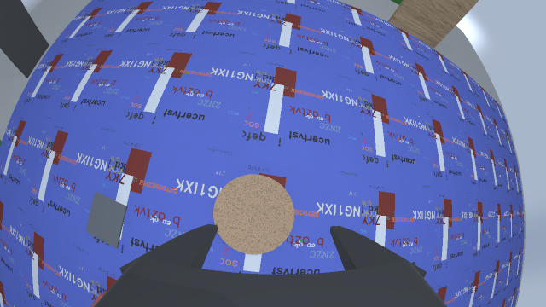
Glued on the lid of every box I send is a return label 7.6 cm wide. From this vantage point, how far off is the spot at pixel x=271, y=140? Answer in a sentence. The z-distance from the camera to the spot at pixel x=271, y=140 is 27.2 cm.
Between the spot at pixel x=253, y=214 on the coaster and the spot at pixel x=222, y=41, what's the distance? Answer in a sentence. The direct distance between the spot at pixel x=253, y=214 on the coaster and the spot at pixel x=222, y=41 works out to 29 cm.
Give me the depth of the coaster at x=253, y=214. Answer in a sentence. The coaster at x=253, y=214 sits 23.3 cm from the camera.
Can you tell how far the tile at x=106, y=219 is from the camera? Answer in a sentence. The tile at x=106, y=219 has a depth from the camera of 19.4 cm.
